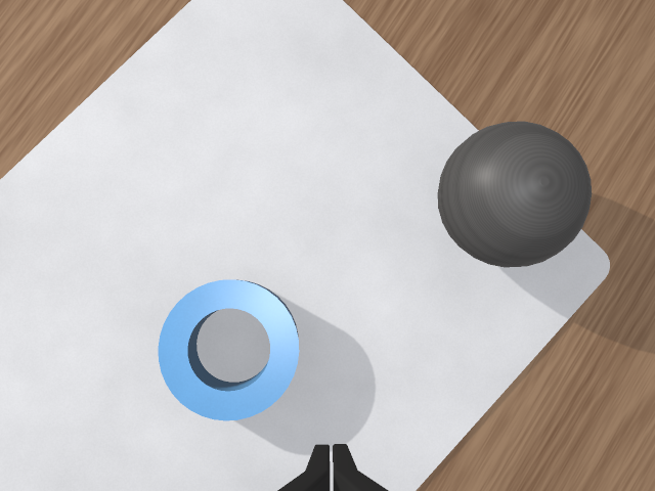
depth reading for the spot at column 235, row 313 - 228 millimetres
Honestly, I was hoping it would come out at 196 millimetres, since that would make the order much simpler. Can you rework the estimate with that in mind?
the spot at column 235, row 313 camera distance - 228 millimetres
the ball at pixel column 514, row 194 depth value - 183 millimetres
